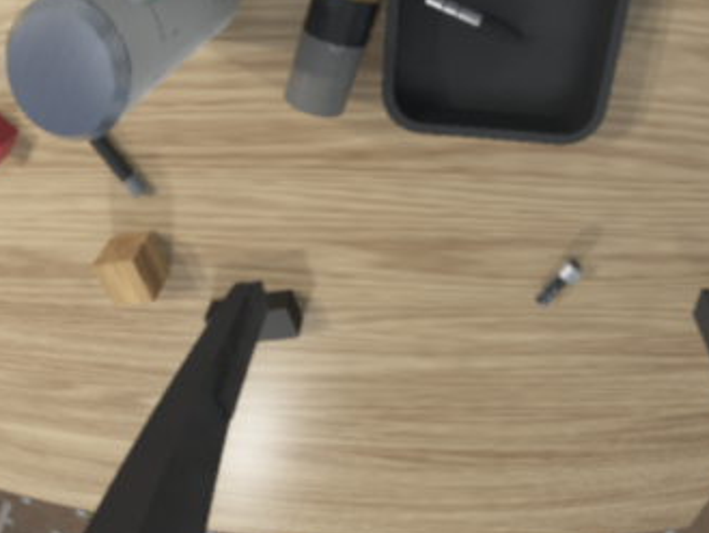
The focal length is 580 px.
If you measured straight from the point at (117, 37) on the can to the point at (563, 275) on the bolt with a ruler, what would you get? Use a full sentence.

The straight-line distance between the point at (117, 37) on the can and the point at (563, 275) on the bolt is 28.5 cm.

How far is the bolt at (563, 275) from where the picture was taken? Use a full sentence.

Along the camera's viewing axis, the bolt at (563, 275) is 34.6 cm out.

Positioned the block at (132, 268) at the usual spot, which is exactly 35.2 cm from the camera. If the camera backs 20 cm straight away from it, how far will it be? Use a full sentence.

It works out to 55.2 cm.

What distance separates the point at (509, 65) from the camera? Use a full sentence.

The depth of the point at (509, 65) is 28.2 cm.

